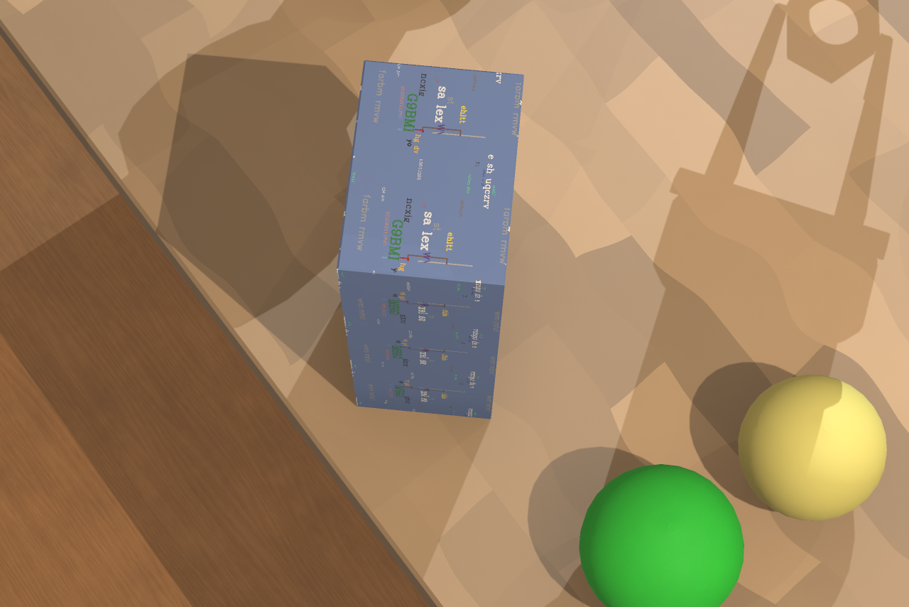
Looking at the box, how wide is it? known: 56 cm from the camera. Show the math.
Depth = 56.0 cm (as stated)
Endpoints: (341, 231), (507, 246)
Size in pixels = sqrt((507 - 341)^2 + (246 - 231)^2) = 167 px
Focal length ≈ 1670 px
True size = depth * size in pixels / focal length = 56.0 * 167 / 1670 = 5.6 cm
